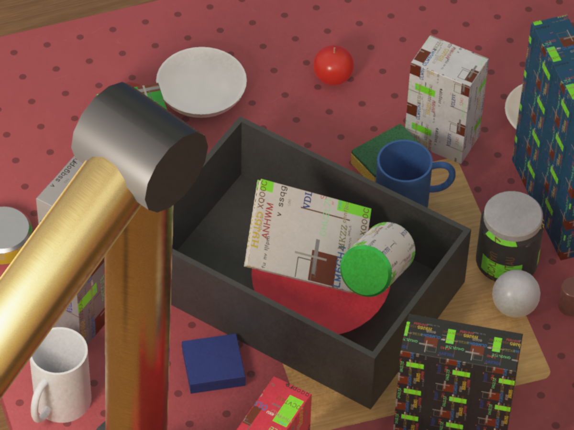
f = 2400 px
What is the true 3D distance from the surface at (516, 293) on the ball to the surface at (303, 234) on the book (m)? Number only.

0.31

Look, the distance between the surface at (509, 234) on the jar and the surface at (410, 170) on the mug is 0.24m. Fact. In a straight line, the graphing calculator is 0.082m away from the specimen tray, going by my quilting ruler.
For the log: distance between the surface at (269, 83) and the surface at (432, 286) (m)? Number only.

0.53

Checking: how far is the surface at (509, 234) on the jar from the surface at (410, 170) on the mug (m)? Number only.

0.24

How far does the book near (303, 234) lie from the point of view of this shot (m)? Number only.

3.34

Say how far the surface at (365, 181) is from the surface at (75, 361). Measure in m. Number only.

0.49

